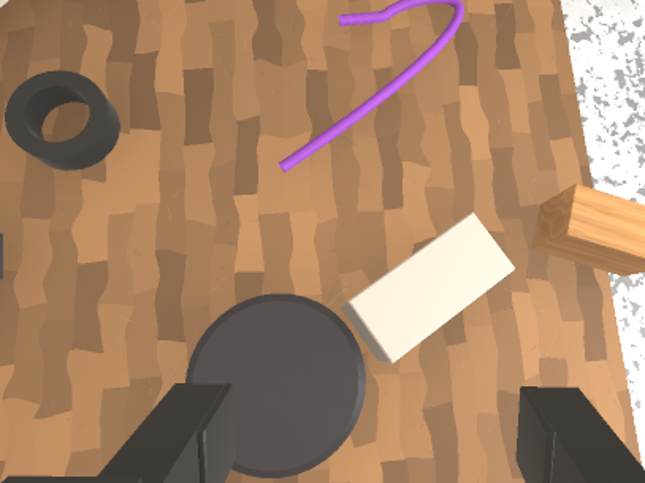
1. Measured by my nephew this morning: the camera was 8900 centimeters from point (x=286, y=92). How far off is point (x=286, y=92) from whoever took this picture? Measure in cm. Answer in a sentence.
About 31.1 centimeters, going by the photo. Is 8900 centimeters a typo?
